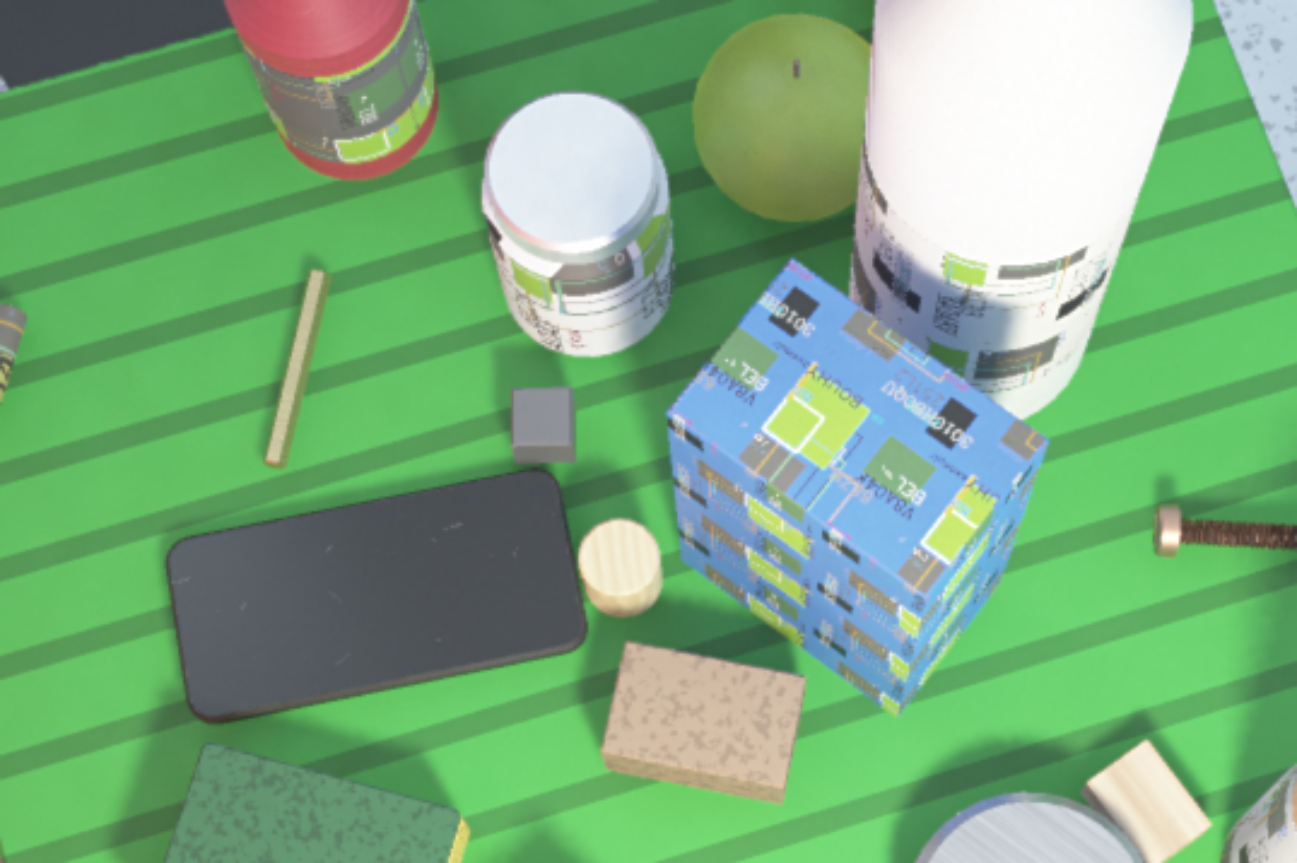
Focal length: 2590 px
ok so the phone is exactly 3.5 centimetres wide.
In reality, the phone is 3.5 centimetres wide.
